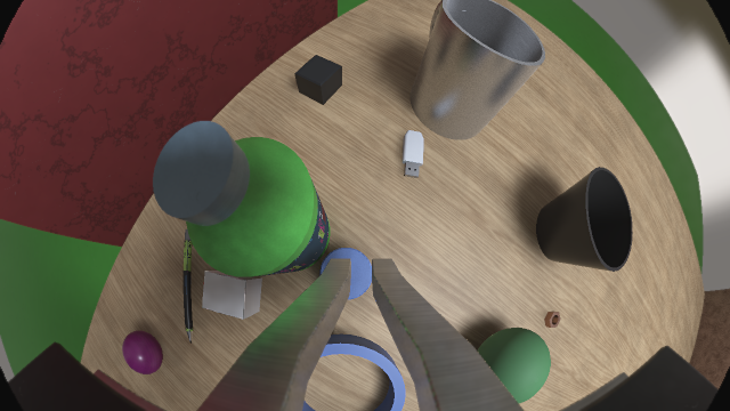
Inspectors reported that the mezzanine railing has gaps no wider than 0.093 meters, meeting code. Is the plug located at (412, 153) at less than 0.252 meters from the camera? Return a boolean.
true
